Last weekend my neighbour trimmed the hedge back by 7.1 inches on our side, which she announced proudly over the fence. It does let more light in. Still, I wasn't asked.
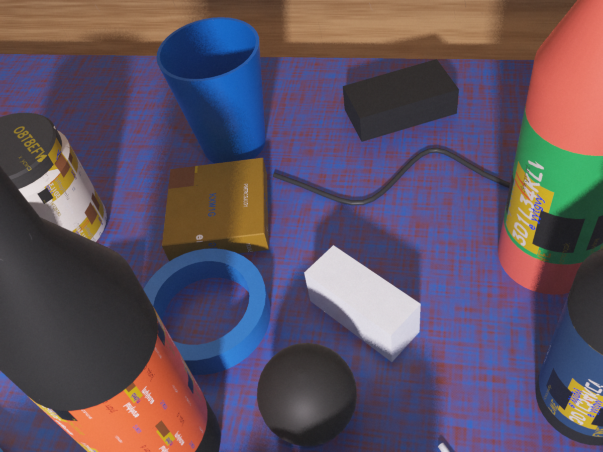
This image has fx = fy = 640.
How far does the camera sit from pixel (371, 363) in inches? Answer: about 18.6 inches
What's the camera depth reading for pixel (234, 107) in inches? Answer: about 21.9 inches
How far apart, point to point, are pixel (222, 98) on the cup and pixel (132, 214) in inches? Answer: about 5.6 inches
